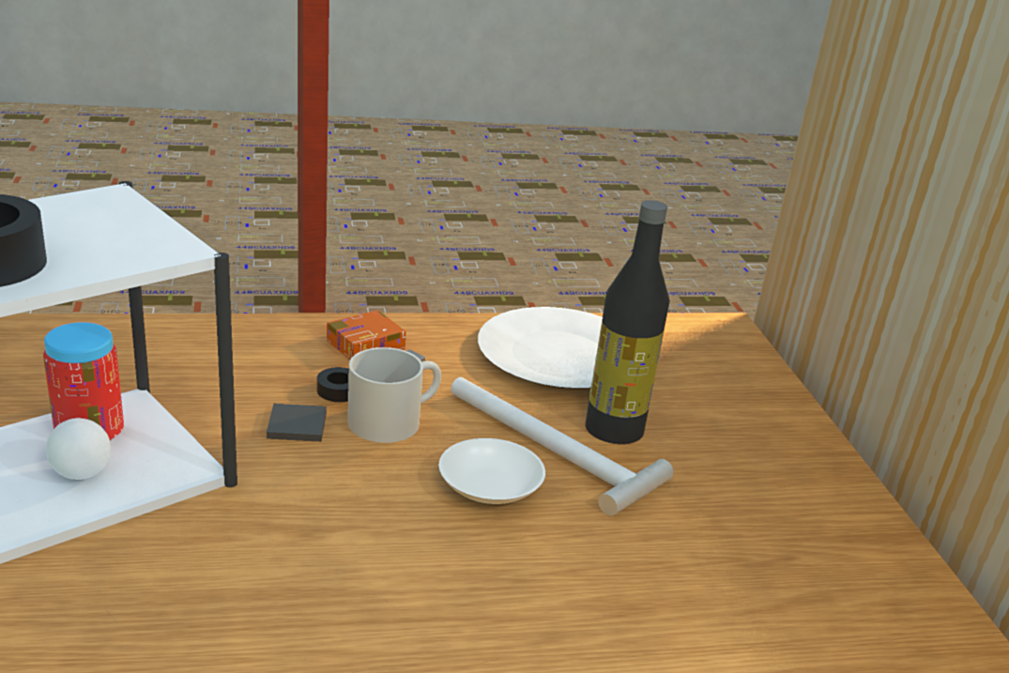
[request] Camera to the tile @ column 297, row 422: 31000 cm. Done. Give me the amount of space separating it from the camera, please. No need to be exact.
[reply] I think there's been a mix-up: it looks like 136 cm, not 31000 cm.
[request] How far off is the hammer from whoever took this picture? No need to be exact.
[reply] I'd estimate 133 cm.
